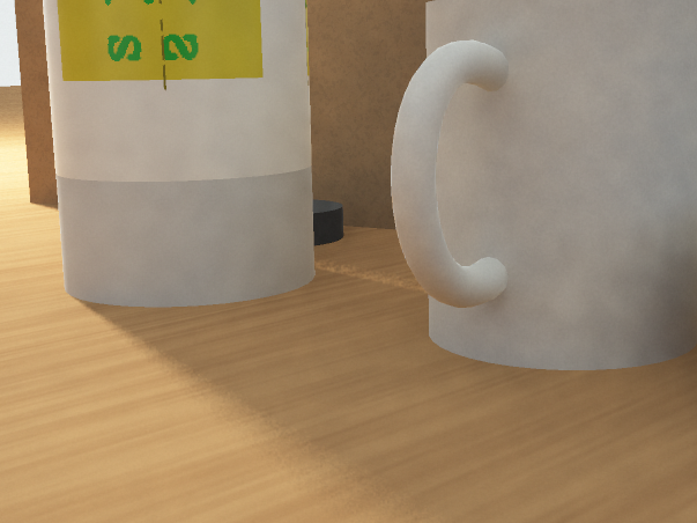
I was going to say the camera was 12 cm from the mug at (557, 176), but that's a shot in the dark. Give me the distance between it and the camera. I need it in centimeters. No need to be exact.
25 cm
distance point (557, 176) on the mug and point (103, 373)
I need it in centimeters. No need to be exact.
12 cm
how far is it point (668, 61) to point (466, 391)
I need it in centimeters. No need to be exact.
9 cm
